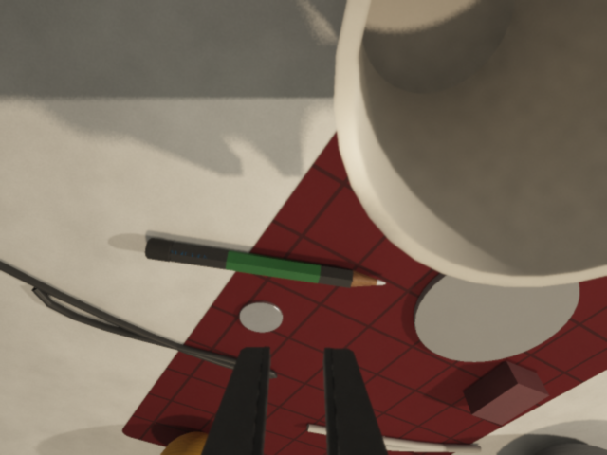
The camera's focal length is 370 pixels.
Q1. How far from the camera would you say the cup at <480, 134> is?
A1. 12 cm.

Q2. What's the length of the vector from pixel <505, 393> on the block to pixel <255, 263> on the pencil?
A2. 18 cm.

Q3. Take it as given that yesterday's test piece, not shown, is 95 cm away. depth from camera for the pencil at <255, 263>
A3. 19 cm.

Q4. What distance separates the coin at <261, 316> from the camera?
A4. 22 cm.

